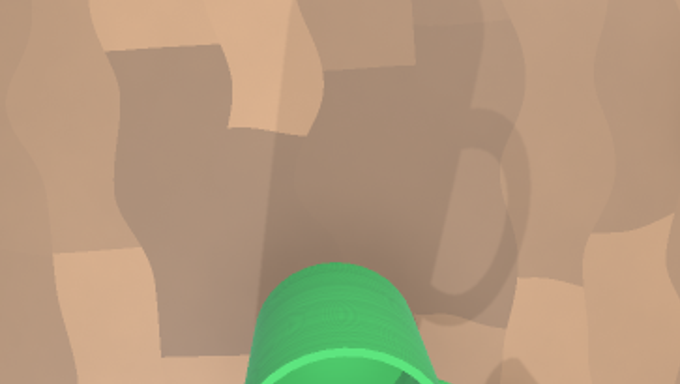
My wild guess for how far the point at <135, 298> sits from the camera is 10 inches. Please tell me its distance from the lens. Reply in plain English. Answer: Maybe 13.6 inches.
